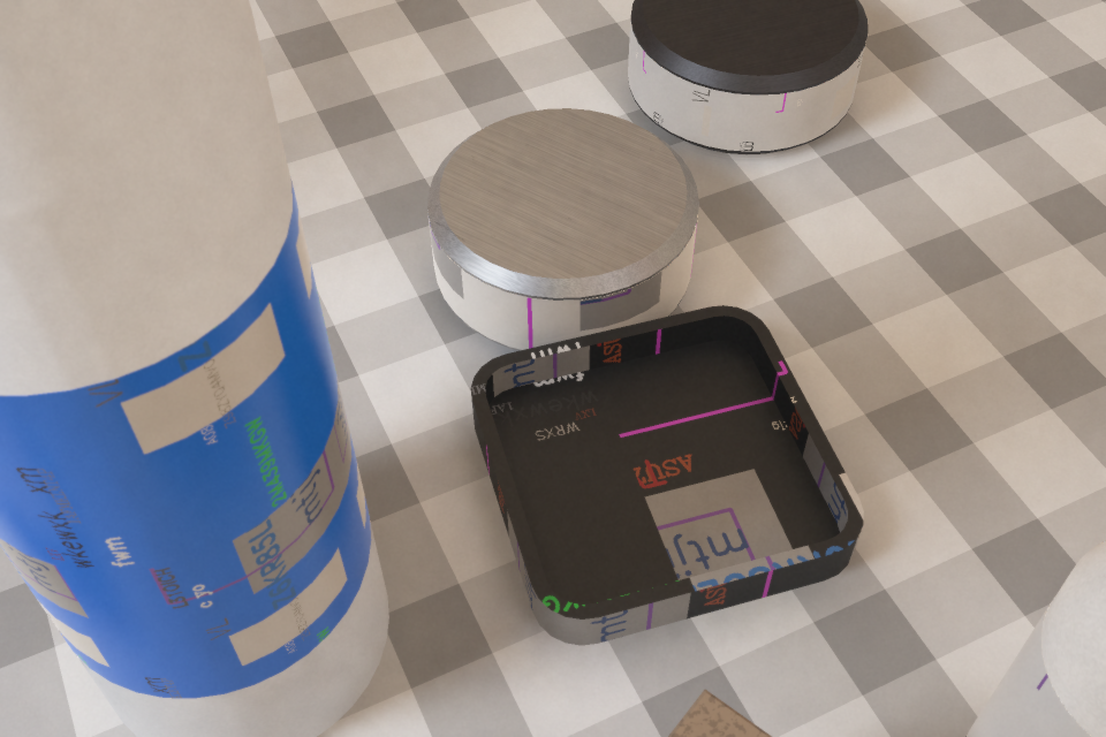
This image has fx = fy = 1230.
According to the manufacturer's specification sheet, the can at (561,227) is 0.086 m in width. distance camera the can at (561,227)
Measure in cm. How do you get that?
Real size ~ 8.6 cm (as stated)
Opposite edges: (432, 252), (697, 191)
Size in the image = sqrt((697 - 432)**2 + (252 - 191)**2) = 272 px
Distance from the camera = focal length * real size / size in the image = 1230 * 8.6 / 272 = 38.9 cm
